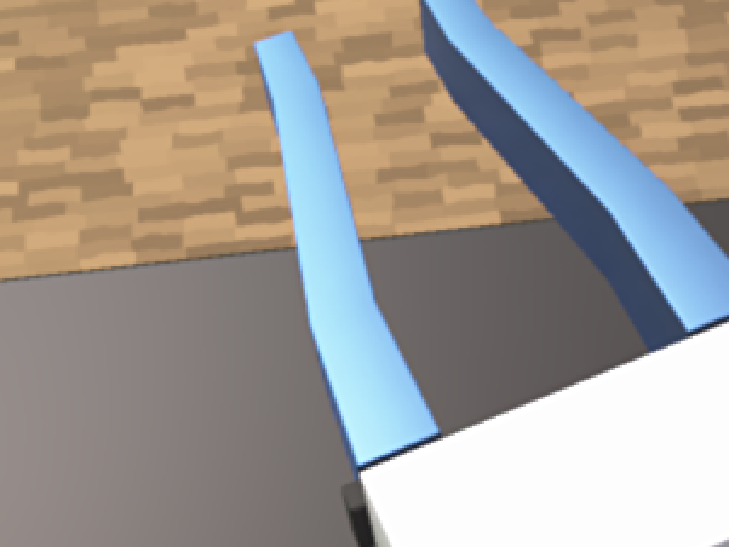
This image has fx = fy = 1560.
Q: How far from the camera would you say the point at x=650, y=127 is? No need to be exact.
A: 56 in.
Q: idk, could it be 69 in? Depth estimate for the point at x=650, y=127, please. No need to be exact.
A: 56 in.
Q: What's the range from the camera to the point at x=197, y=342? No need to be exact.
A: 22 in.
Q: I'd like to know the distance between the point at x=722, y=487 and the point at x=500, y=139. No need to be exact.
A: 5 in.
